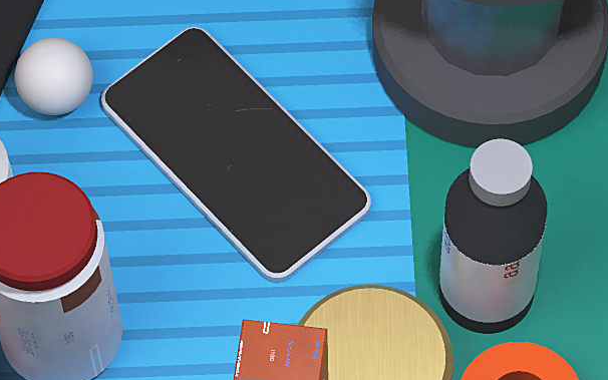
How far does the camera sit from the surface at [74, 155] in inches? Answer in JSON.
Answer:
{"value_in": 53.5}
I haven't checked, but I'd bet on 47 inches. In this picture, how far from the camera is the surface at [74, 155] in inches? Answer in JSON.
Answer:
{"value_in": 53.5}
